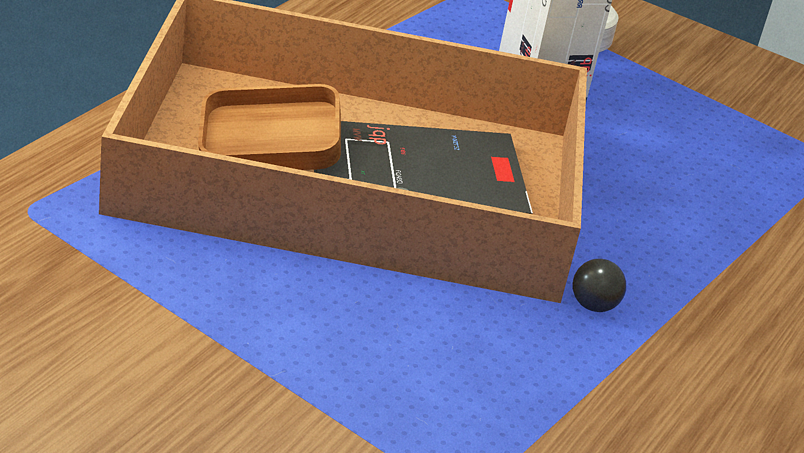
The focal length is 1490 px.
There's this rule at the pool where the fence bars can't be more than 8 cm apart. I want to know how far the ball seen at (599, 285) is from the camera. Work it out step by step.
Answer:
Actual size ≈ 4.2 cm
Edges: (572, 285), (626, 285)
Size in the image = 626 - 572 = 54 px
Distance from the camera = focal length * actual size / size in the image = 1490 * 4.2 / 54 = 115.9 cm
